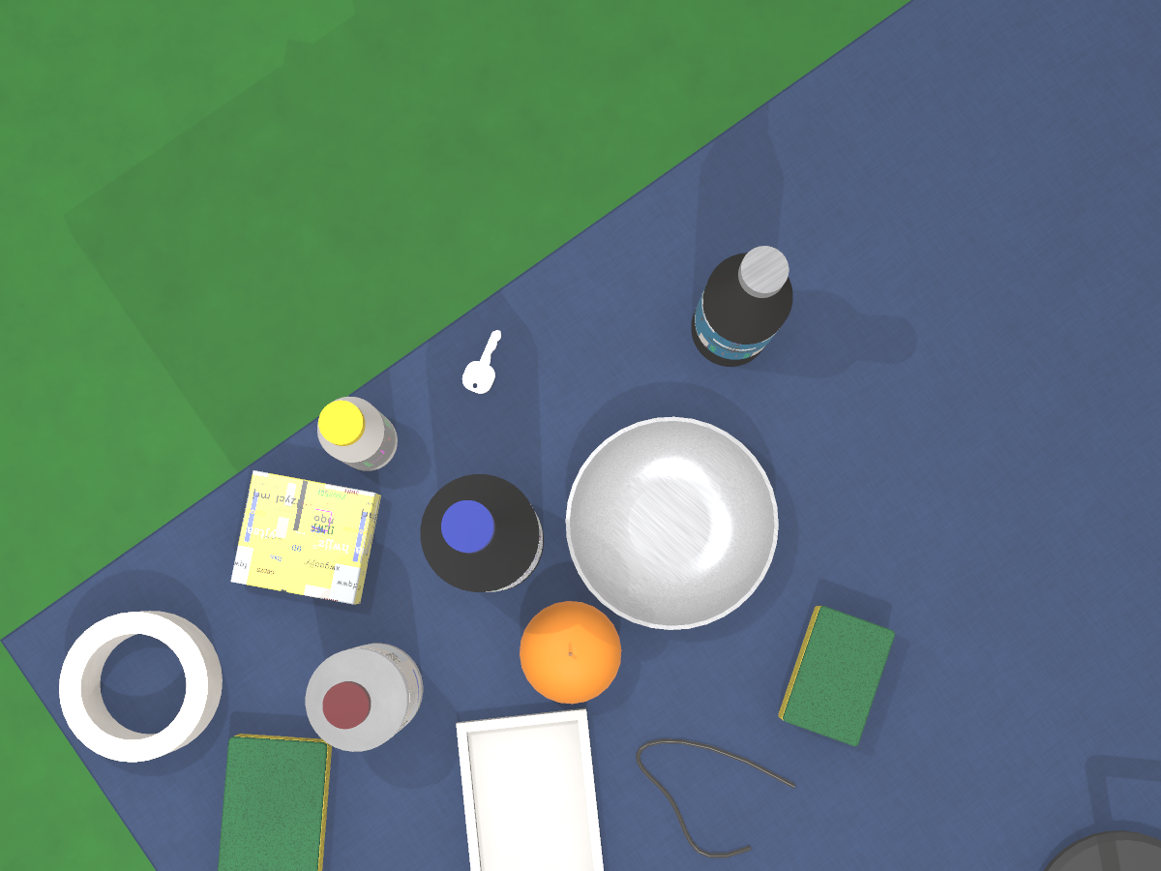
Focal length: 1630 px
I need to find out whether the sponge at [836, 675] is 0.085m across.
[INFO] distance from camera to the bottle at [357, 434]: 1.097m
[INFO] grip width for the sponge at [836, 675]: 0.062m
